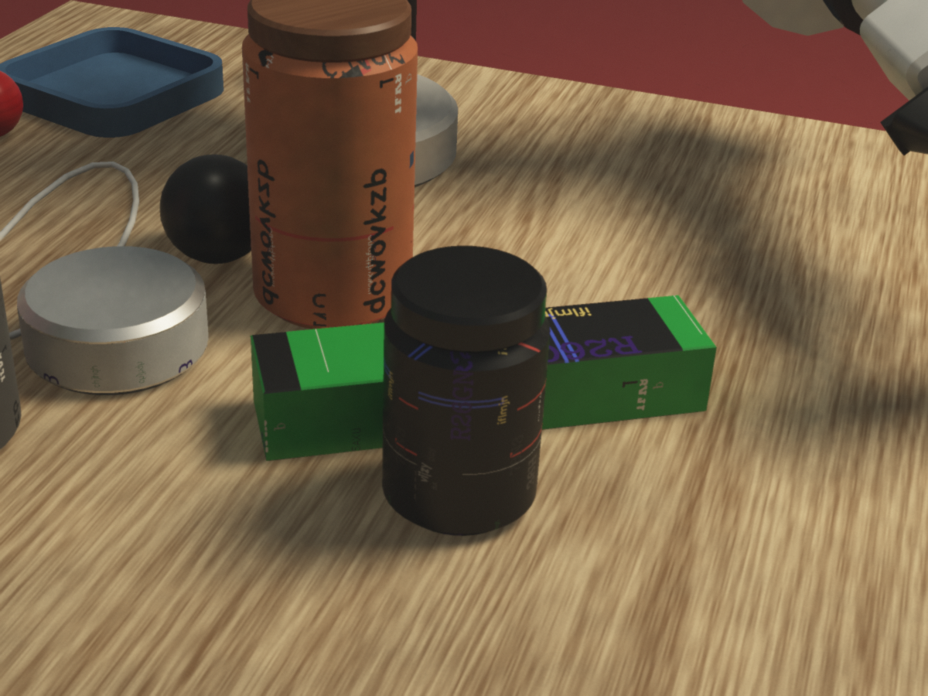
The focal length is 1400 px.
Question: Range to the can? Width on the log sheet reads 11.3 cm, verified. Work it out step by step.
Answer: Real size = 11.3 cm (your figure)
Edges: (20, 327), (206, 313)
Size in the image = sqrt((206 - 20)^2 + (327 - 313)^2) = 187 px
Distance from the camera = focal length * real size / size in the image = 1400 * 11.3 / 187 = 84.6 cm
